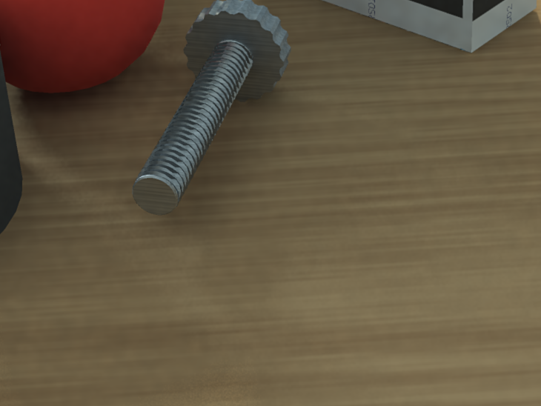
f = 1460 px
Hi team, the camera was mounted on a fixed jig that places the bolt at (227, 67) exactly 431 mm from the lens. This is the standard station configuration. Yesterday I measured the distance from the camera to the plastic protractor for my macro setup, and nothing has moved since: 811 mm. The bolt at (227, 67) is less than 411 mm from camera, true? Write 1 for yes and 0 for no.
0
